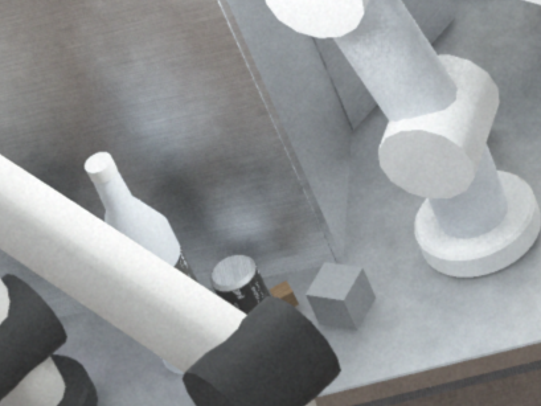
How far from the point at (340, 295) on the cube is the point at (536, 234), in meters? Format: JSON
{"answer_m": 0.23}
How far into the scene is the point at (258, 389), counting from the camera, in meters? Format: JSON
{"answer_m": 2.49}
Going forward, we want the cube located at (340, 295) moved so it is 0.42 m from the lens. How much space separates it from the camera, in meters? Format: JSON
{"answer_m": 3.01}
